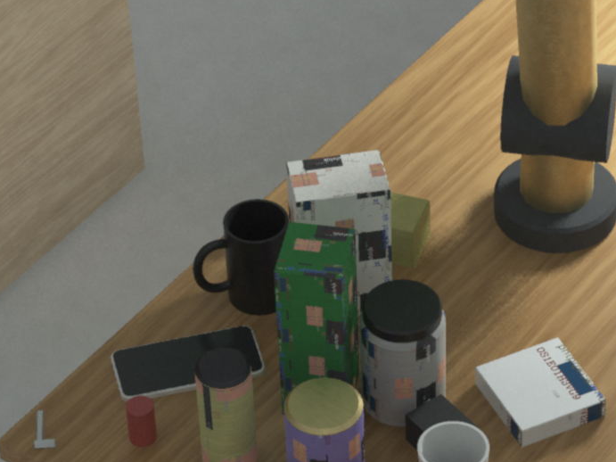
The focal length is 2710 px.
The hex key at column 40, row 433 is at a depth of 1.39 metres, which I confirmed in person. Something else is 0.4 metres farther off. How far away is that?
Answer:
1.79 metres
